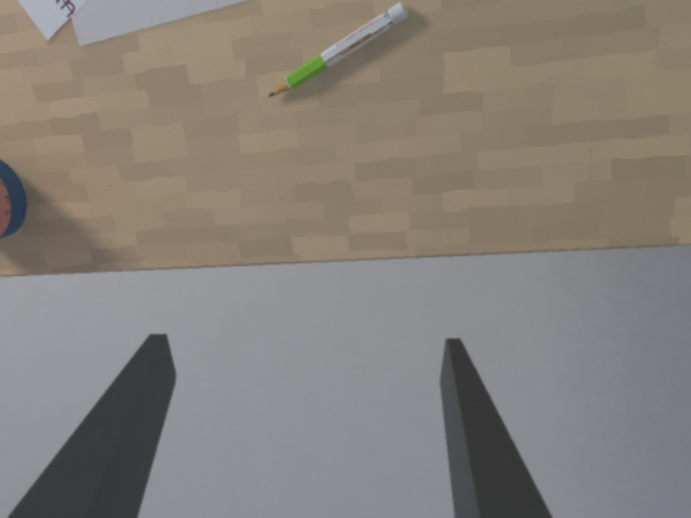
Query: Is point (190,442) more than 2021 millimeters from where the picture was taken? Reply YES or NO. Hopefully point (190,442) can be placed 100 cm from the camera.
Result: NO
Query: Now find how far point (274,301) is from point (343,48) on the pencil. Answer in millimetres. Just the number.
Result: 914
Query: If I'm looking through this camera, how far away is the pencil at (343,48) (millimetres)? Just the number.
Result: 338
